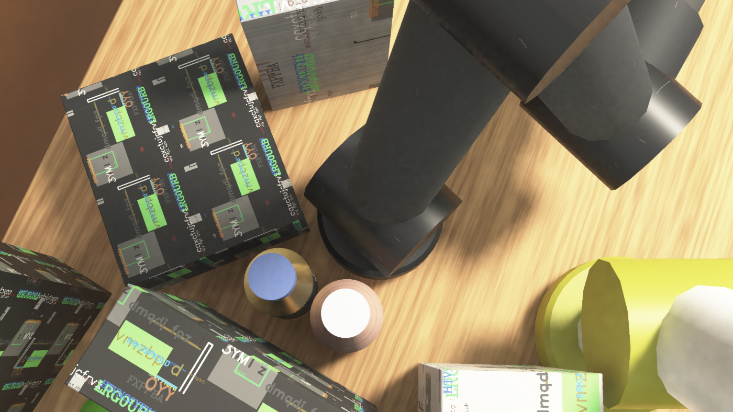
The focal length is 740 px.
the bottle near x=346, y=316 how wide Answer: roughly 5 cm
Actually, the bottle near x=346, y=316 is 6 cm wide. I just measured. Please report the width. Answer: 6 cm
